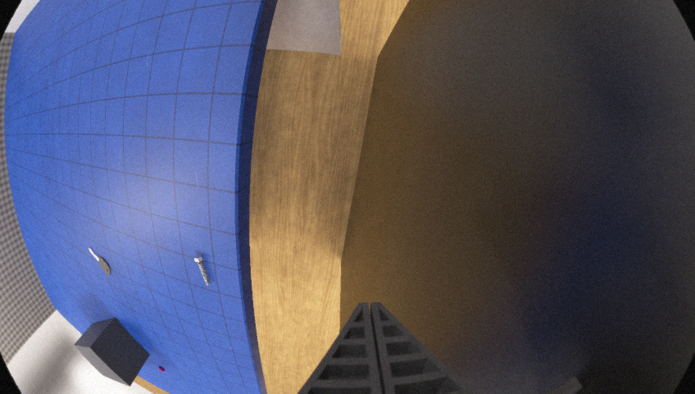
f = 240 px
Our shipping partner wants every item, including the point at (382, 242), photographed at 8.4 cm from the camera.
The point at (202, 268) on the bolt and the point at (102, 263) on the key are 21.1 cm apart.
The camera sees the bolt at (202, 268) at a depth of 18.3 cm.
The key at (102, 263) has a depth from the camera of 19.3 cm.
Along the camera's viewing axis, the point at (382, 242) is 36.9 cm out.
